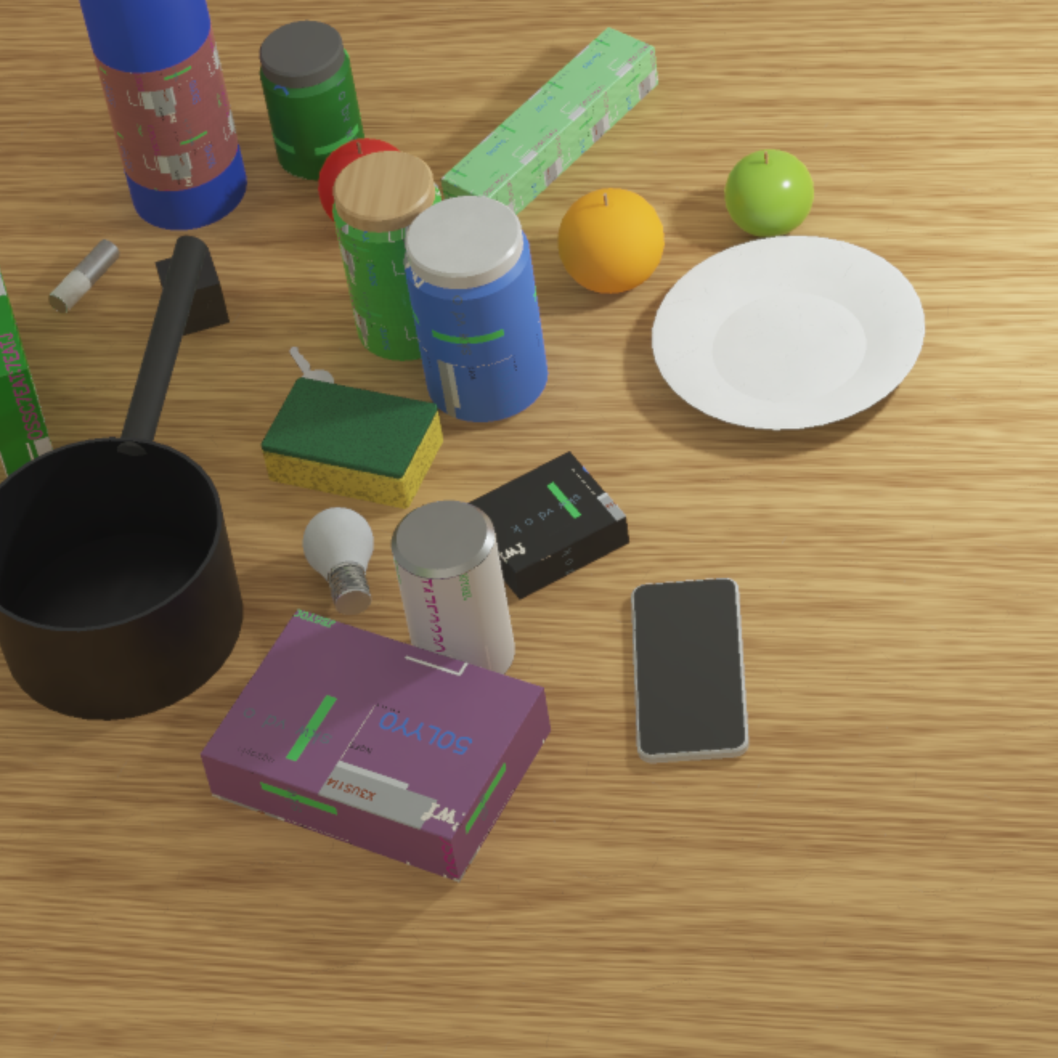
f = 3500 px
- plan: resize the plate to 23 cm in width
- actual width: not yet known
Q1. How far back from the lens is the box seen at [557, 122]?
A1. 257 cm

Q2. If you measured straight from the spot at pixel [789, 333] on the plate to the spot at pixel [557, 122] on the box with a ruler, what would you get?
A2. 26 cm

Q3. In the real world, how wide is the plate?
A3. 19 cm

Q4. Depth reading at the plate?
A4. 244 cm

